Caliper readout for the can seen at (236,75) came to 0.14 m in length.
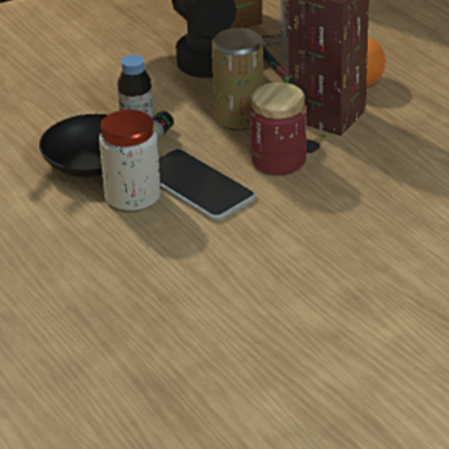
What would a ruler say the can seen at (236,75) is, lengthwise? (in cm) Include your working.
True size ~ 14.0 cm (from the question)
Answer: 14.0 cm
